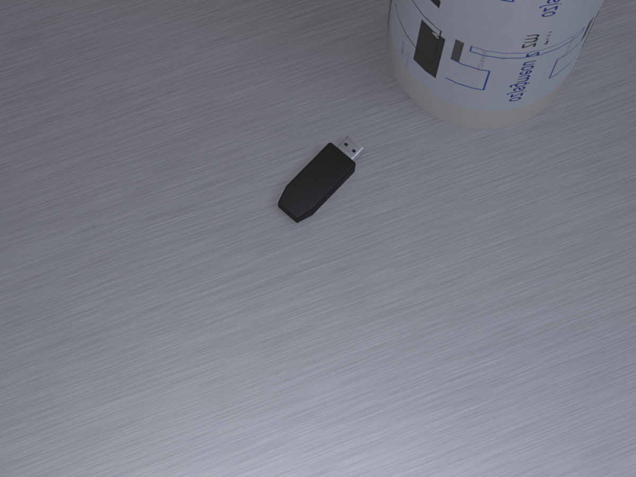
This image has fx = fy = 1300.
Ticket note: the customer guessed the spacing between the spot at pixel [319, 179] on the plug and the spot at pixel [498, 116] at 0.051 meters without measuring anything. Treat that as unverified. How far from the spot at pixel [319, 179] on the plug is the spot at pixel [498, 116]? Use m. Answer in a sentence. The straight-line distance between the spot at pixel [319, 179] on the plug and the spot at pixel [498, 116] is 0.067 metres.
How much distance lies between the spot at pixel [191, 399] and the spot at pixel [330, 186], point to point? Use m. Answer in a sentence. A string stretched from the spot at pixel [191, 399] to the spot at pixel [330, 186] would measure 0.087 metres.
